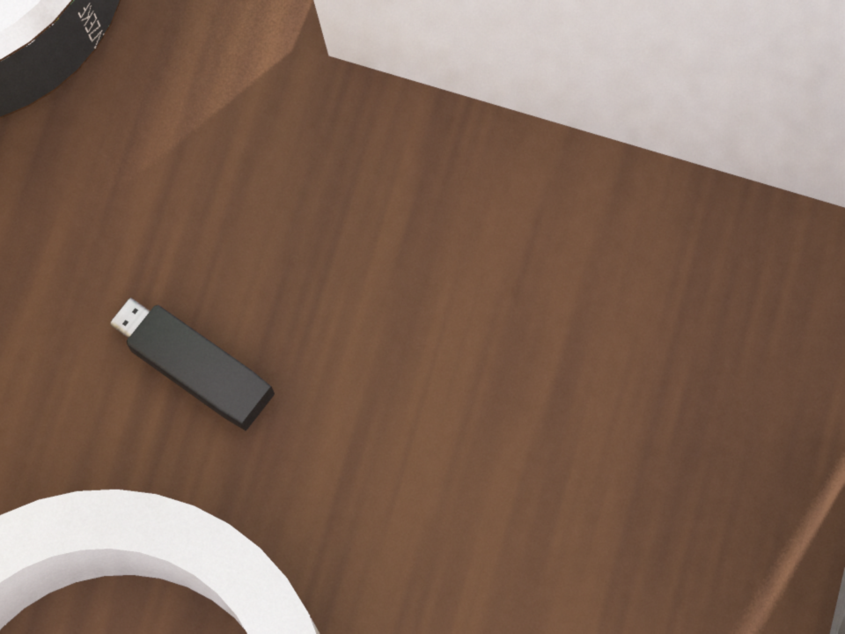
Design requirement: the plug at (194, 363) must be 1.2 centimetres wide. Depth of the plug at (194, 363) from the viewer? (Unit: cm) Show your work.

Actual size ≈ 1.3 cm
Edge pixels: (175, 382), (206, 338)
Apparent size = √((206 − 175)² + (382 − 338)²) = 54 px
Focal length ≈ 2410 px
Depth = focal length × actual size ÷ apparent size = 2410 × 1.3 ÷ 54 = 58.0 cm
